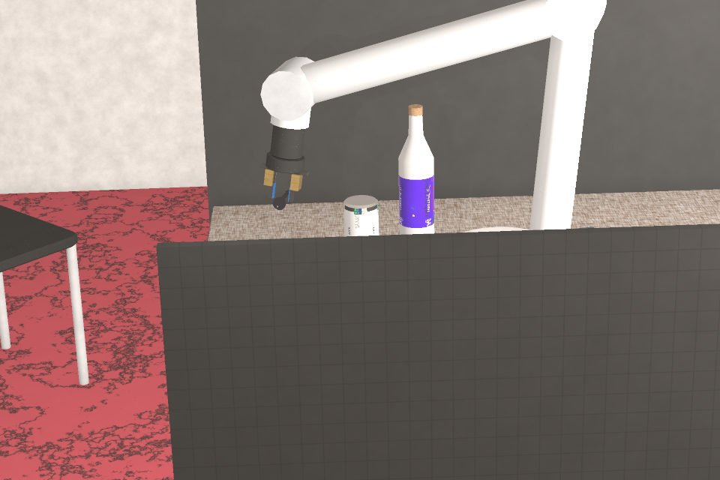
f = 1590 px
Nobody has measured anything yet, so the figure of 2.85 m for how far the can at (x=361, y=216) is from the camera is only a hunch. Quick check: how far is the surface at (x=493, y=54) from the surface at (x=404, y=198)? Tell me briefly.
Close to 0.43 m.

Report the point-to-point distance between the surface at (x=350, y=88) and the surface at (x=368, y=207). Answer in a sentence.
The distance is about 0.44 m.

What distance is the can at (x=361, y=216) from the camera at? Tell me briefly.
Approximately 3.35 m.

